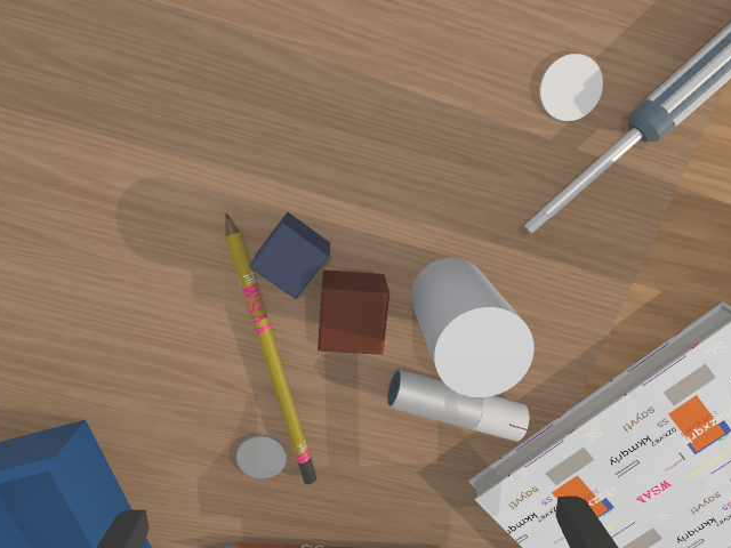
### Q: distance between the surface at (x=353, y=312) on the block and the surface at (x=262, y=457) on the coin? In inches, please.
4 inches.

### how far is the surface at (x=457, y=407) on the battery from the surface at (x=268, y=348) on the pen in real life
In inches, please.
3.5 inches.

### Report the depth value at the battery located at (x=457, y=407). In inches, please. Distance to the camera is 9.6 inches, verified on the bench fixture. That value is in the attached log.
9.6 inches.

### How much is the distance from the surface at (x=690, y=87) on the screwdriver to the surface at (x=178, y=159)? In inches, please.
8.4 inches.

